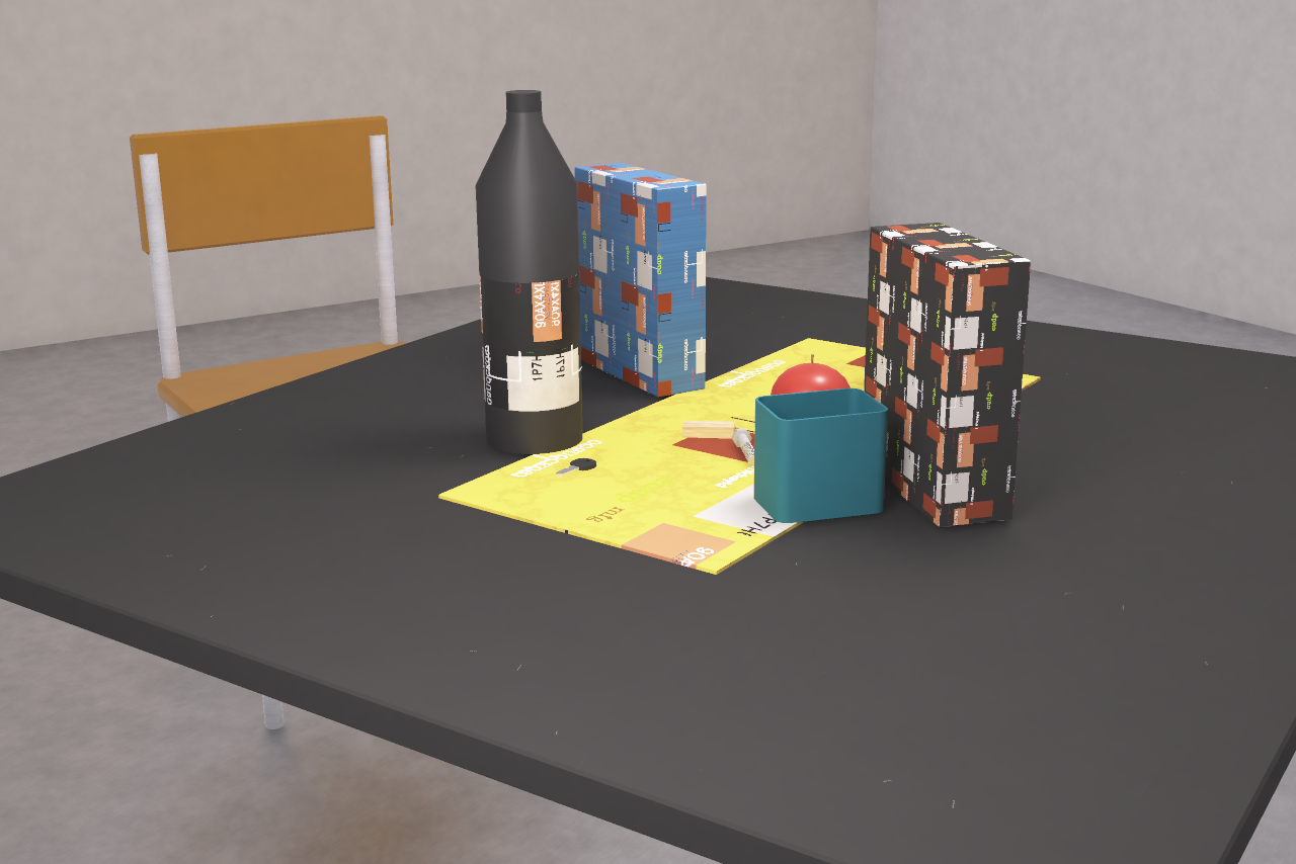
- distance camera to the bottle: 132 centimeters
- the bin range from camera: 120 centimeters
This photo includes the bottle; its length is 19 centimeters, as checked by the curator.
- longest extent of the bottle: 19 centimeters
